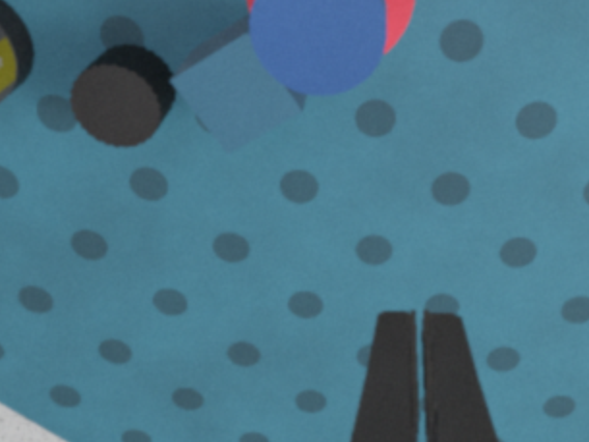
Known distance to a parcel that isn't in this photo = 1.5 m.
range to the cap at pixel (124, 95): 0.265 m
